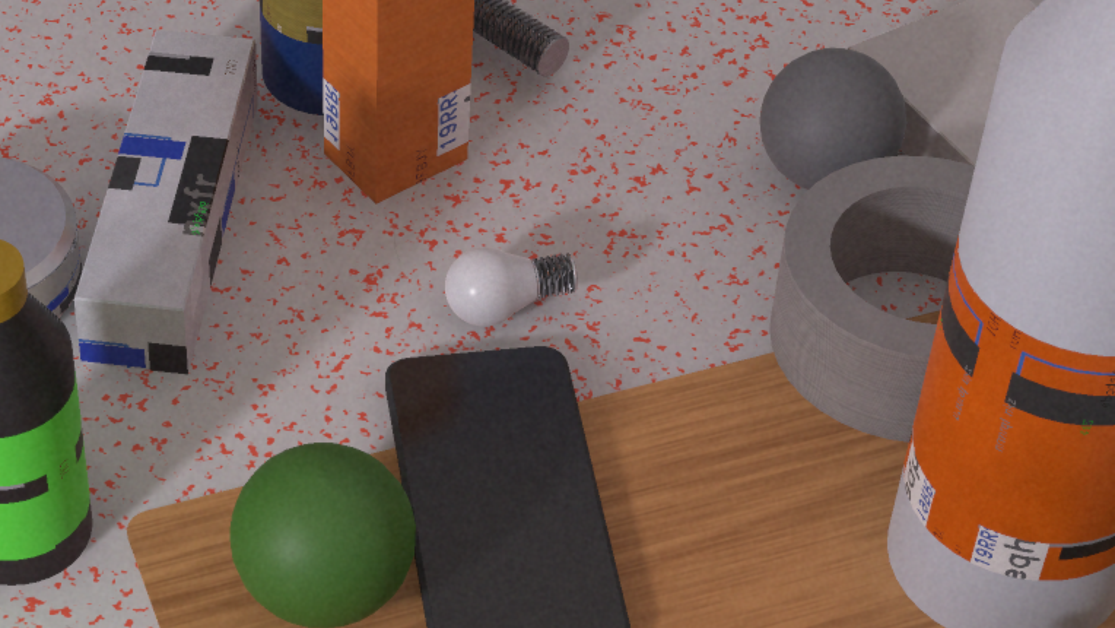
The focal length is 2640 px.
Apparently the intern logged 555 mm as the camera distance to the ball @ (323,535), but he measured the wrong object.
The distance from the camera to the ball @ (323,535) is 913 mm.
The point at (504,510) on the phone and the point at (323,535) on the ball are 100 mm apart.
